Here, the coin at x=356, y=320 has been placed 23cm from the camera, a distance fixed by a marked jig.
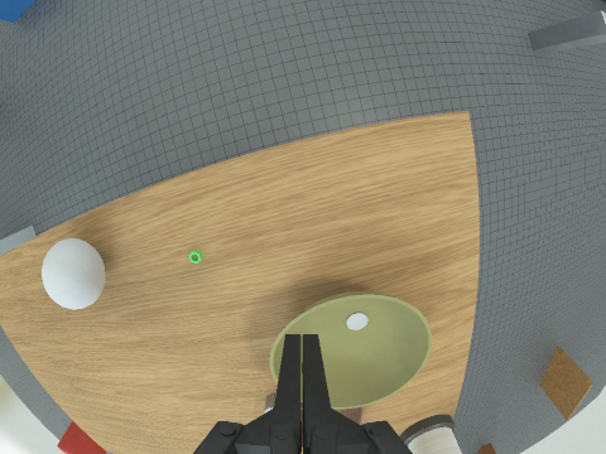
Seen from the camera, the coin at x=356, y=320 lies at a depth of 23cm.
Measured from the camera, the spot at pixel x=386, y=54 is 81cm away.
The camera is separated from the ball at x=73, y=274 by 16cm.
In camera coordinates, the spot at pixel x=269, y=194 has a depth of 20cm.
